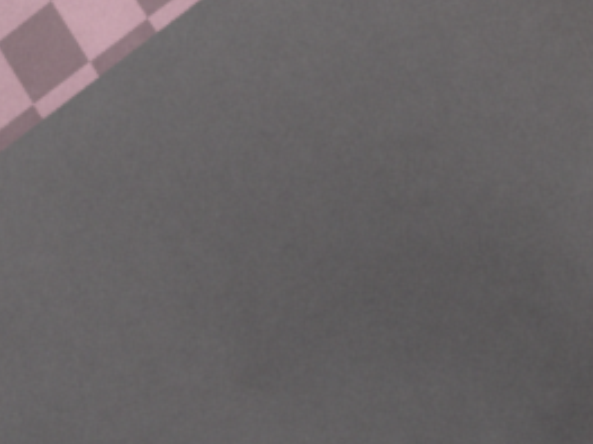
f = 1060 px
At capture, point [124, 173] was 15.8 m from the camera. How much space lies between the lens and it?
15.8 m can't be right. It looks like about 15.8 centimeters.
